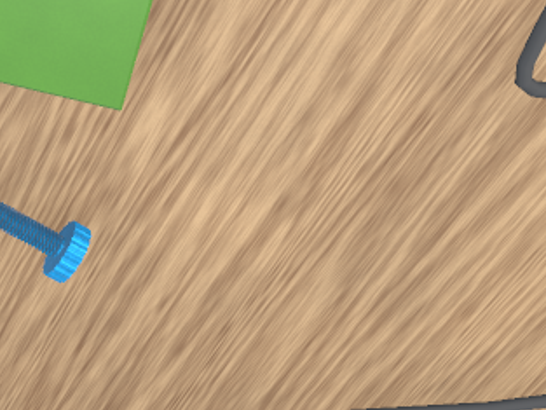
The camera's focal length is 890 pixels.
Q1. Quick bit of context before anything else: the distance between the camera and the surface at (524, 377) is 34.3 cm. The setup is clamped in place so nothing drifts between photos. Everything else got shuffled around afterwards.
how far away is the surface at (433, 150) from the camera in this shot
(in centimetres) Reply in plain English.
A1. The depth is 28.5 cm.

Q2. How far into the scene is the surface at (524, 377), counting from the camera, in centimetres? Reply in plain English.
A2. No need to estimate: it's 34.3 cm.

